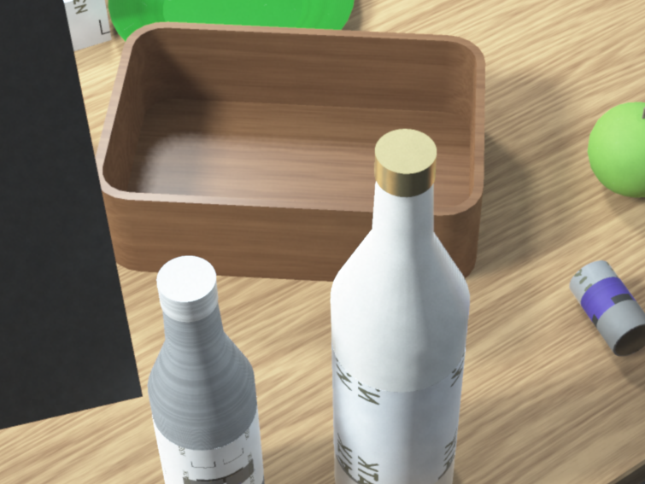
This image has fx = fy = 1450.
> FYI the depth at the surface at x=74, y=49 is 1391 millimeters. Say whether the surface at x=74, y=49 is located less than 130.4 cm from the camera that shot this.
no
